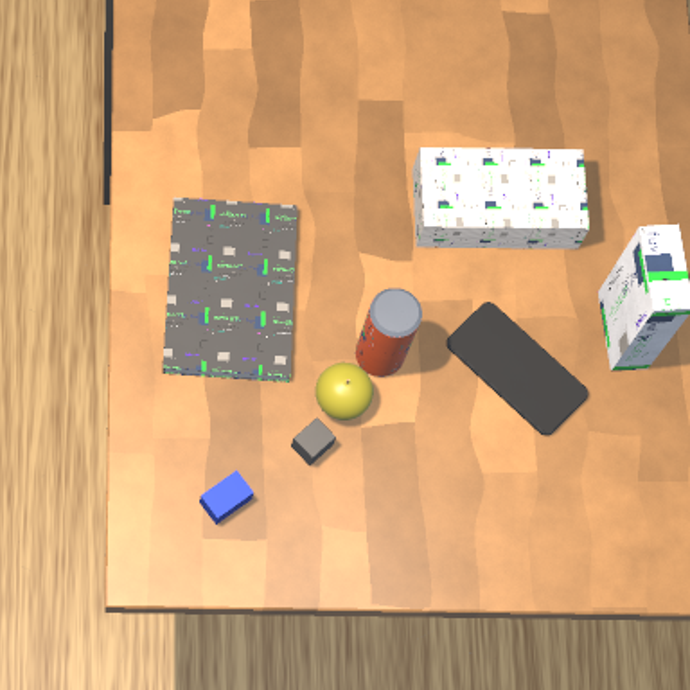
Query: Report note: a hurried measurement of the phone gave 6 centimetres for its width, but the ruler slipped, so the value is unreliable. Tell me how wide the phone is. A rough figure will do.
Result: Approximately 7 centimetres
